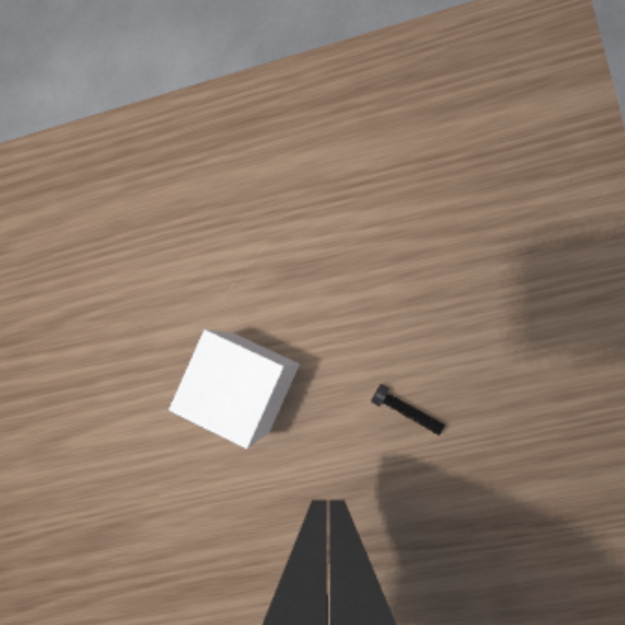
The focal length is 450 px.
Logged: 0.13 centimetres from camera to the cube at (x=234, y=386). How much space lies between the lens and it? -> About 17.3 centimetres, going by the photo. Is 0.13 centimetres a typo?
